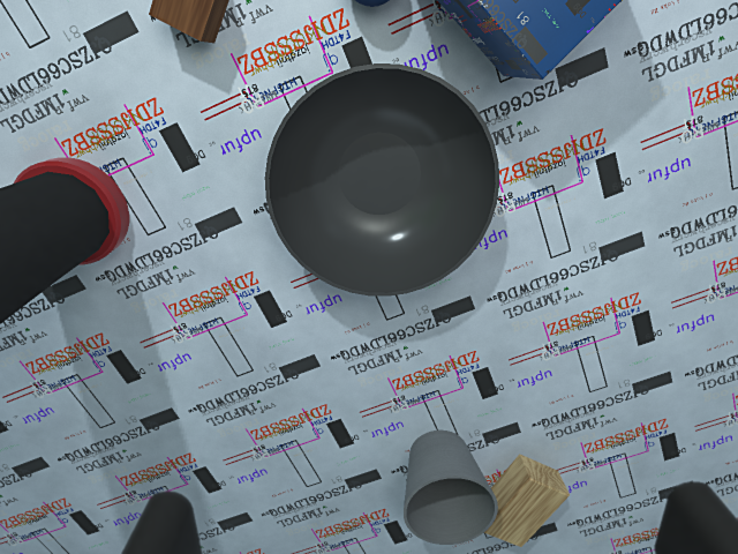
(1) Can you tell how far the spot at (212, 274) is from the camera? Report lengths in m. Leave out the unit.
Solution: 0.455
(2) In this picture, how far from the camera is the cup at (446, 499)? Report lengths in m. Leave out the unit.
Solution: 0.528
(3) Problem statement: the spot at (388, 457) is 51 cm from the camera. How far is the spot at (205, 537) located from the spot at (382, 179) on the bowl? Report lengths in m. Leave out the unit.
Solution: 0.445
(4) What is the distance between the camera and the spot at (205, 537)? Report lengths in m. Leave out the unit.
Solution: 0.551
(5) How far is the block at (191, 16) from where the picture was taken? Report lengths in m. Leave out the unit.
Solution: 0.316
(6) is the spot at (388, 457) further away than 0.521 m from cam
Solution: no
